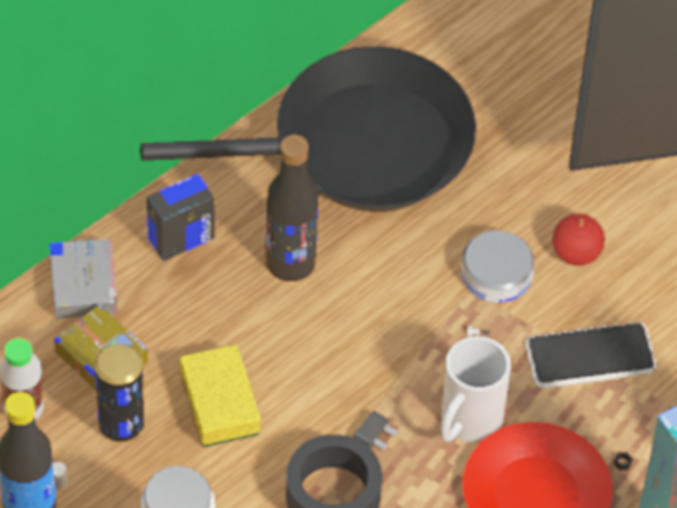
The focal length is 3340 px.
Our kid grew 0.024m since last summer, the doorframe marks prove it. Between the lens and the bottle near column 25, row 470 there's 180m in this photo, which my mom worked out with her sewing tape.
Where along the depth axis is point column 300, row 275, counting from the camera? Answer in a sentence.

Point column 300, row 275 sits about 3.92m away.

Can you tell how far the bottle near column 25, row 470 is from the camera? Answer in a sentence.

180m can't be right. It looks like about 3.61m.

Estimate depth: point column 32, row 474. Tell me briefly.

Looks like 3.62m.

